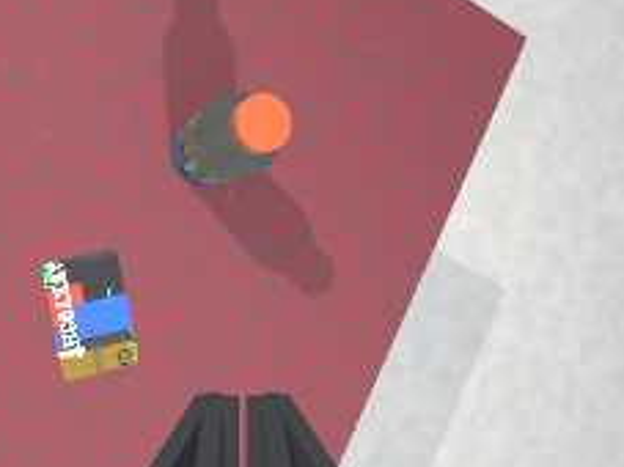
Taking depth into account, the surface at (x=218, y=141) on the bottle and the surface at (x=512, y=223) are 147.1 centimeters apart.
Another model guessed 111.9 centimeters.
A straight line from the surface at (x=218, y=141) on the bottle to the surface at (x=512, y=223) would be 147.1 centimeters long.
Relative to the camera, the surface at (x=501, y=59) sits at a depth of 54.1 centimeters.
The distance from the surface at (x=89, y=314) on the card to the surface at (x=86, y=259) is 4 centimeters.
